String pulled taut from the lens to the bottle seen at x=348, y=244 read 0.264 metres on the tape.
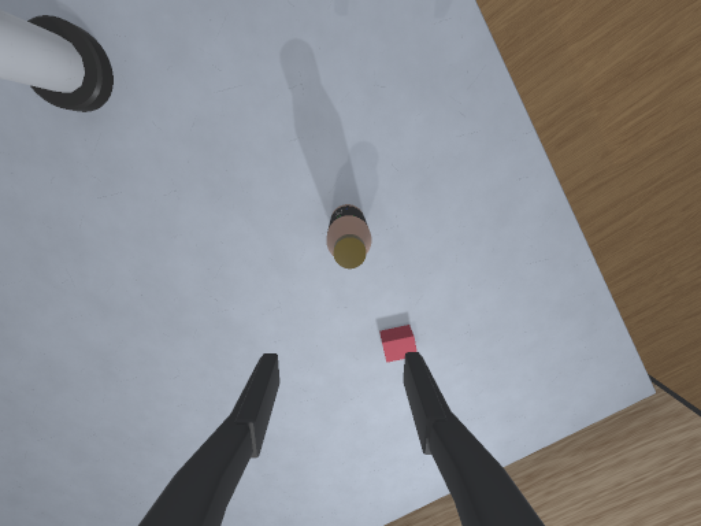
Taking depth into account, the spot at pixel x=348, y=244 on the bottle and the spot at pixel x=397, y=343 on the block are 0.23 metres apart.
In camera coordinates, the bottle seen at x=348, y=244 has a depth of 0.264 metres.
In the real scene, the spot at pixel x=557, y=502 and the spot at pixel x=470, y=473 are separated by 0.621 metres, point to point.
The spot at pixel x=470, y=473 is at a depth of 0.072 metres.
